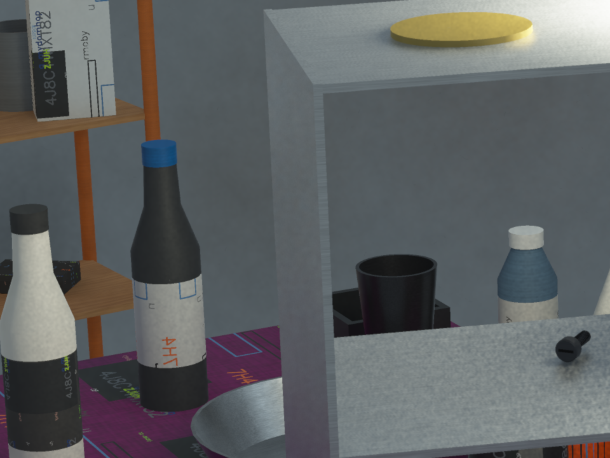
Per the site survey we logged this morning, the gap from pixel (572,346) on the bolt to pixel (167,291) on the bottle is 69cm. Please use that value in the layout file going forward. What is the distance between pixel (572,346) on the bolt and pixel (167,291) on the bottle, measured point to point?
69cm.
